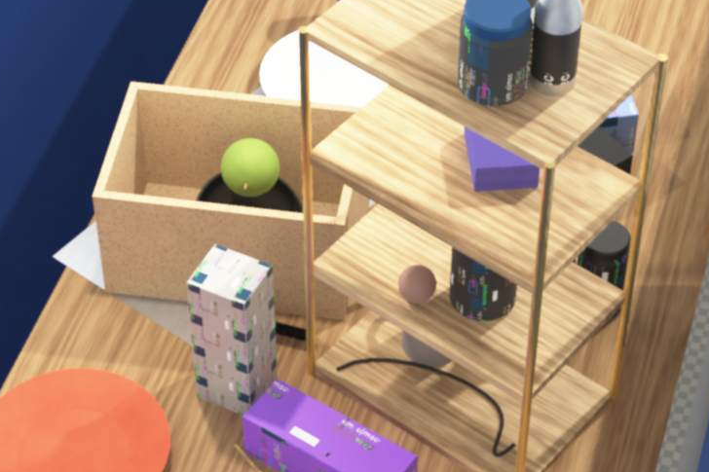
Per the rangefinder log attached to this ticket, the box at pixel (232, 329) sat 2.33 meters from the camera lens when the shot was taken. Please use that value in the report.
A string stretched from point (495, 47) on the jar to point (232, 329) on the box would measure 0.55 meters.
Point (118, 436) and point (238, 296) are 0.25 meters apart.
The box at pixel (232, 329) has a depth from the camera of 2.33 meters.
